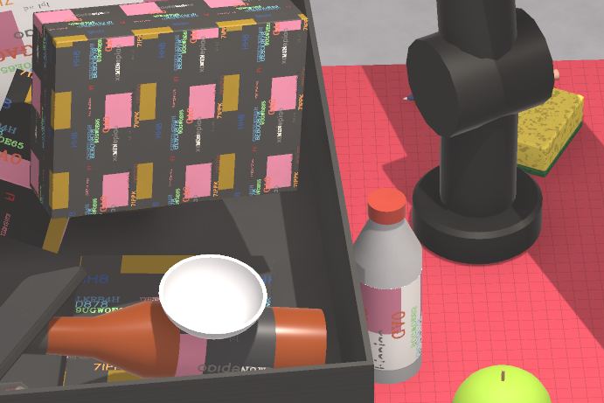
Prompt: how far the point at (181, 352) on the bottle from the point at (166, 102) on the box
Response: 0.19 m

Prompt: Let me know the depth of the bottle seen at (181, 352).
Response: 2.31 m

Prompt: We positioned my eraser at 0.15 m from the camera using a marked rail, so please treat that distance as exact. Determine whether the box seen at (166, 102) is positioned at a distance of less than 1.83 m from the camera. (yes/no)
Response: no

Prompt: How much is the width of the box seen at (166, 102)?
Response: 0.21 m

